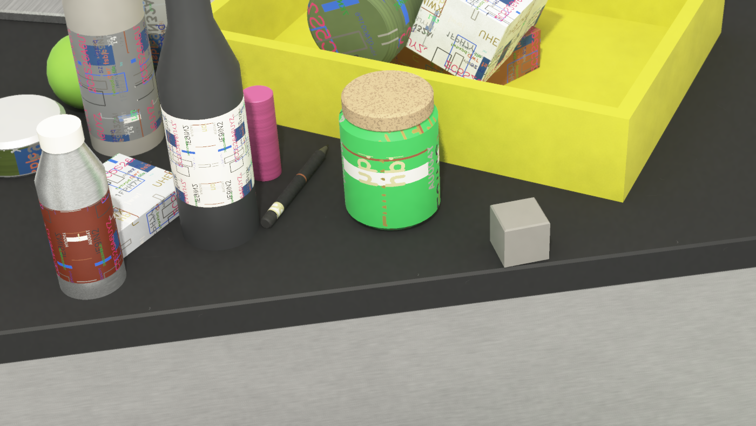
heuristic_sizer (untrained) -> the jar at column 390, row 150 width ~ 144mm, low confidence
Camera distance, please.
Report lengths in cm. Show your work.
Actual size: about 7.2 cm
Edges: (341, 151), (438, 149)
Apparent size = sqrt((438 - 341)^2 + (151 - 149)^2) = 97 px
Focal length: about 1290 px
Depth = focal length * actual size / apparent size = 1290 * 7.2 / 97 = 95.8 cm
